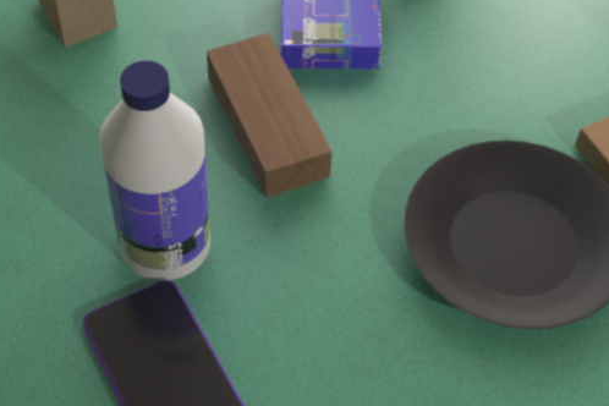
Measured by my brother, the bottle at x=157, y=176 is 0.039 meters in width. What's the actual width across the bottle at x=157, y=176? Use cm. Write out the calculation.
True size = 3.9 cm (as stated)
There's nothing to calculate: the width is 3.9 cm.
